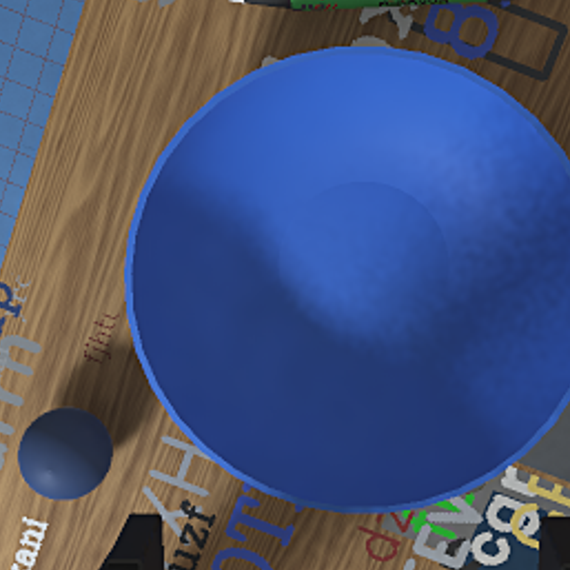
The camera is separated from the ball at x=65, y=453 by 419 mm.
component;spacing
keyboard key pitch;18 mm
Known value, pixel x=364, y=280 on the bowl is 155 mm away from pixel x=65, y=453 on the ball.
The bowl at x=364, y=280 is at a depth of 424 mm.
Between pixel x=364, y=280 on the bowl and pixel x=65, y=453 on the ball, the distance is 155 mm.
